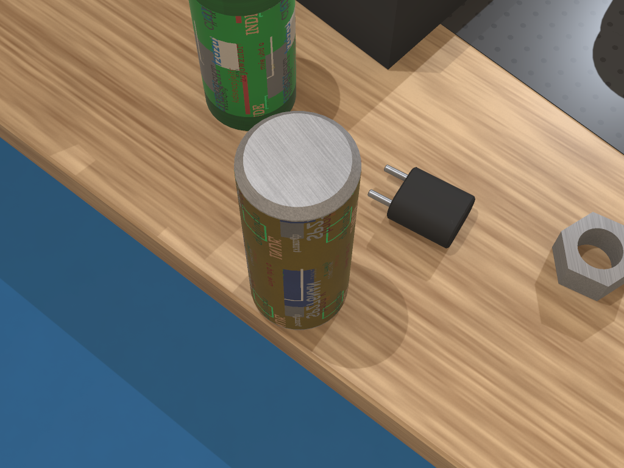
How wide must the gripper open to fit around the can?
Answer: 50 mm
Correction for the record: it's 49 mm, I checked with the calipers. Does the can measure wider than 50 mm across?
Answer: No
